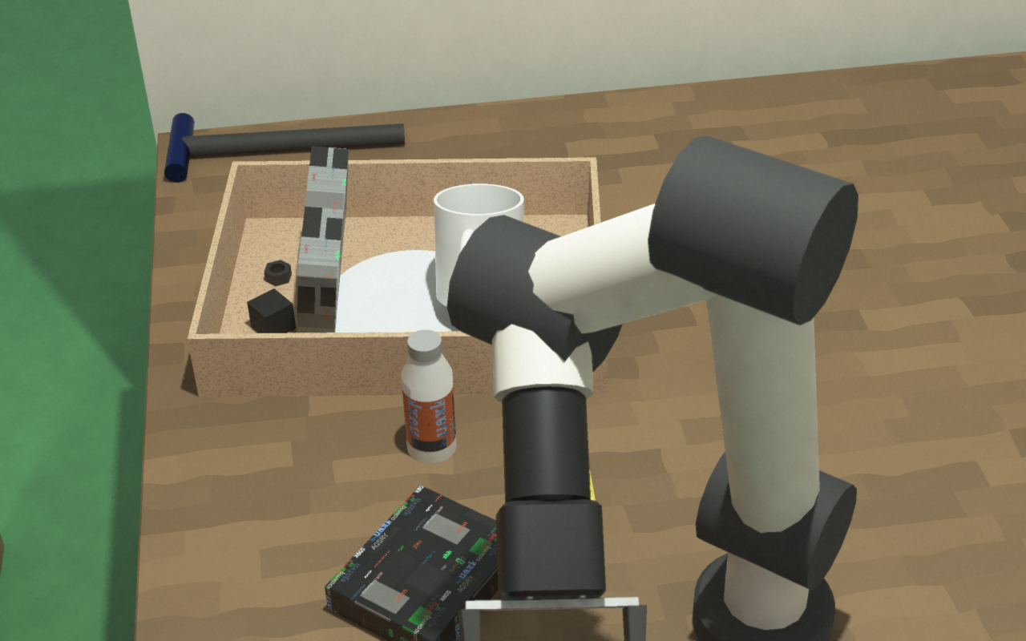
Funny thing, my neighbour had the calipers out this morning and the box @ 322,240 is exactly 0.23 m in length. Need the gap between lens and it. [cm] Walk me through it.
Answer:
Actual size ≈ 23.0 cm (your figure)
Opposite edges: (313, 331), (330, 147)
Size in the image = √((330 − 313)² + (331 − 147)²) = 185 px
Focal length ≈ 1550 px
Depth = focal length × actual size / size in the image = 1550 × 23.0 / 185 = 192.7 cm
